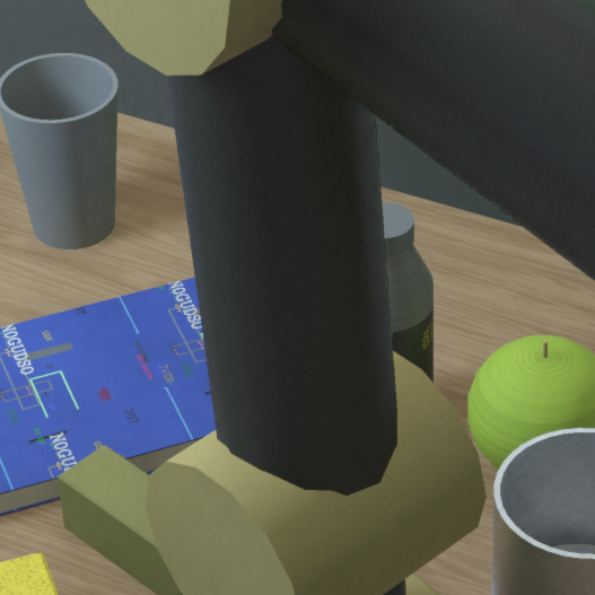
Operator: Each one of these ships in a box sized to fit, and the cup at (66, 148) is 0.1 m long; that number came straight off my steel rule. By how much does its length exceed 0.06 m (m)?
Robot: 0.04 m
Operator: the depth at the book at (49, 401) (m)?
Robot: 1.16 m
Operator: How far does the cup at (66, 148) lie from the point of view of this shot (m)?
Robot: 1.22 m
